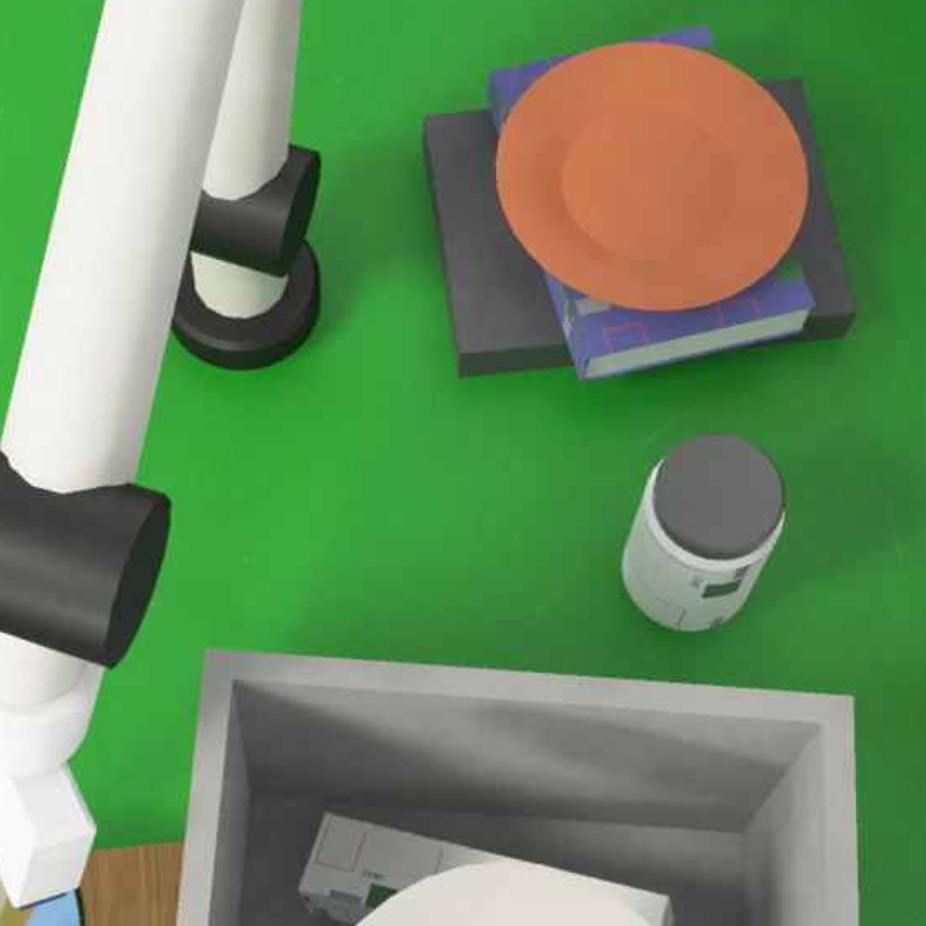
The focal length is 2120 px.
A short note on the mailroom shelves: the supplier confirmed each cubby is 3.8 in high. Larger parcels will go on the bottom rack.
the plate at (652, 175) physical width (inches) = 7.2
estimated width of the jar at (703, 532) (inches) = 2.8
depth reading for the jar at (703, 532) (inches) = 43.8
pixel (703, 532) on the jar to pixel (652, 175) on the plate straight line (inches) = 10
